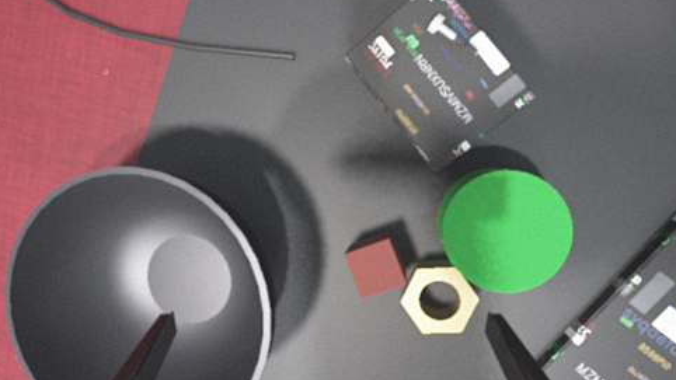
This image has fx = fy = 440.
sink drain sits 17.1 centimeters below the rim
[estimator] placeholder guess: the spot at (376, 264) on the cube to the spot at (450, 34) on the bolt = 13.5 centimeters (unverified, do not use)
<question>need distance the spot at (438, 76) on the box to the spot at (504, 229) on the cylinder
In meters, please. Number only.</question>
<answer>0.075</answer>
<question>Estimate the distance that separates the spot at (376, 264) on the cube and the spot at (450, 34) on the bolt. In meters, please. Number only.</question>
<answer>0.109</answer>
